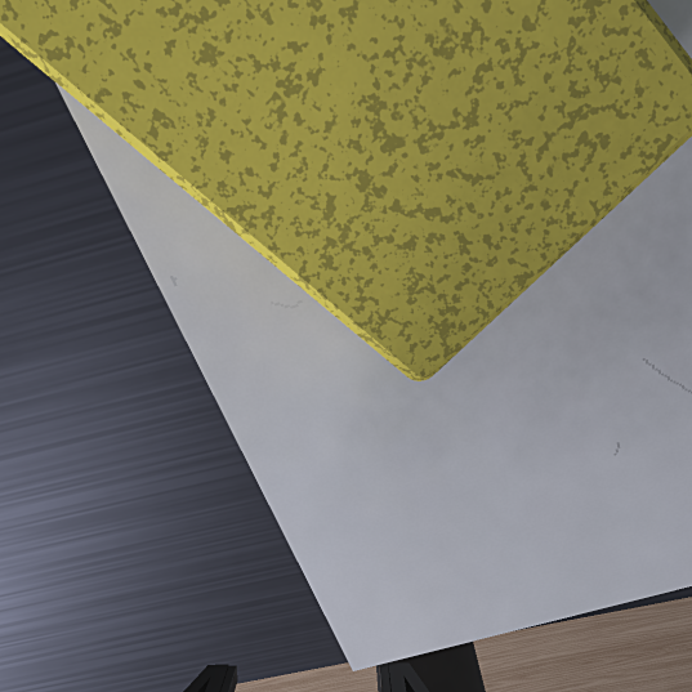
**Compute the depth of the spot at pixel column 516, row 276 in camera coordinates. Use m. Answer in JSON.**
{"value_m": 0.099}

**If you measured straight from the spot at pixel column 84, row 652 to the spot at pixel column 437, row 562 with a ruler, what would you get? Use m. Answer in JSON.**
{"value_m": 0.115}

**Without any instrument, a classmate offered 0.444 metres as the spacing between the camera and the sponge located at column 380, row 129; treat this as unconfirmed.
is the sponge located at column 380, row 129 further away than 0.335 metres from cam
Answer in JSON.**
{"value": false}

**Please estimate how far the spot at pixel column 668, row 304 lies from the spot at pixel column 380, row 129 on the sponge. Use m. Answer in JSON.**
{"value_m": 0.088}

